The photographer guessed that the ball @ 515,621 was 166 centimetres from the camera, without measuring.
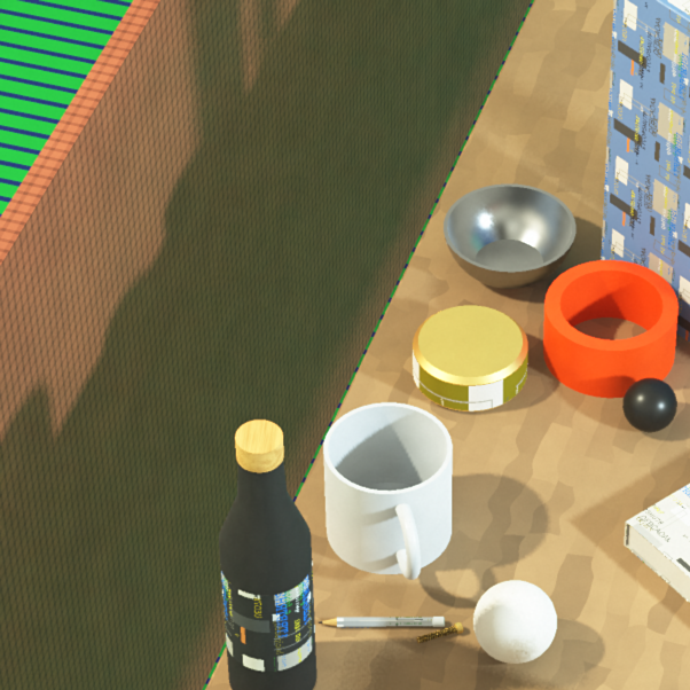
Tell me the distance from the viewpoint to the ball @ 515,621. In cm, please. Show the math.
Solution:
Actual span ≈ 5.6 cm
Edges: (473, 621), (556, 621)
Apparent span = 556 - 473 = 83 px
Focal length ≈ 3220 px
Distance from the camera = focal length * actual span / apparent span = 3220 * 5.6 / 83 = 217.3 cm
